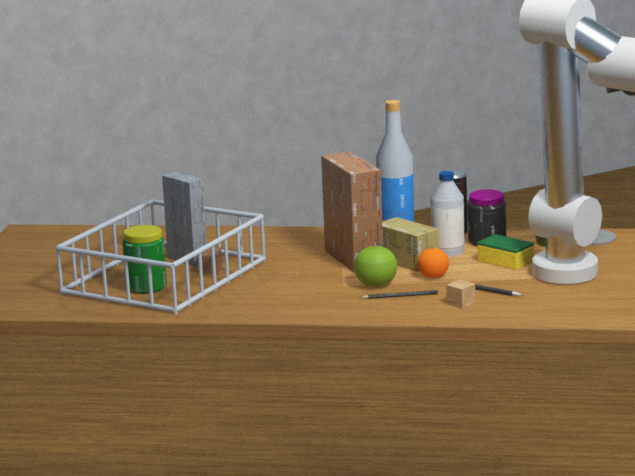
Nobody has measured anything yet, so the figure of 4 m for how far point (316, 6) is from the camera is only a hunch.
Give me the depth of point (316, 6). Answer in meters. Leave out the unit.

6.6

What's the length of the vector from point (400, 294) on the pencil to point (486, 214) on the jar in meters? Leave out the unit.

0.3

